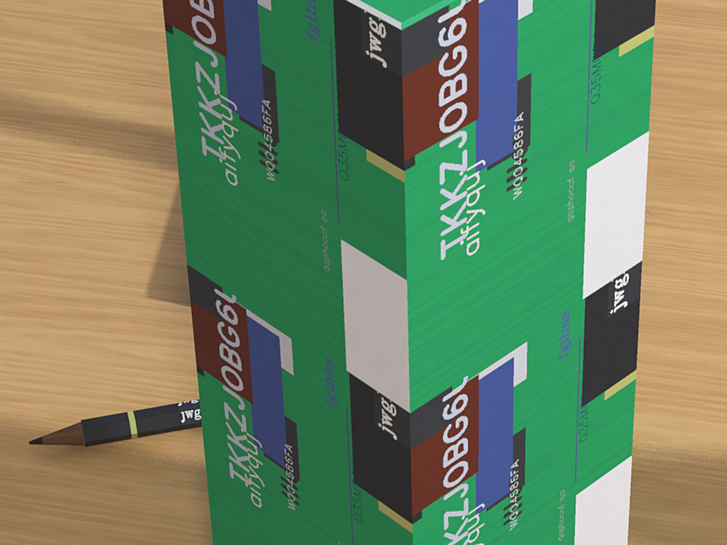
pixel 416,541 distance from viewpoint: 541 mm
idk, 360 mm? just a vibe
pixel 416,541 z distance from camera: 541 mm
